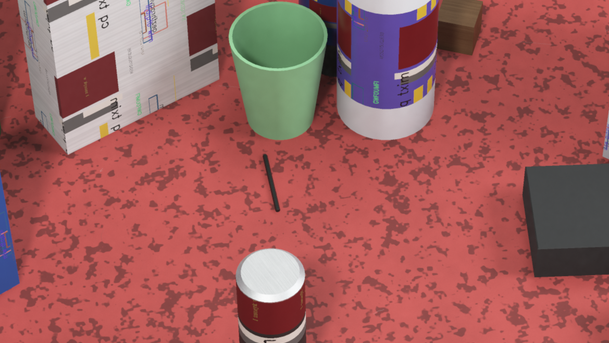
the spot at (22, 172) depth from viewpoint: 1.85 metres
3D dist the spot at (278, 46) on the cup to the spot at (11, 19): 0.28 metres
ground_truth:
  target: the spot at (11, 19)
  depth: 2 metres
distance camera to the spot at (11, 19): 2 metres
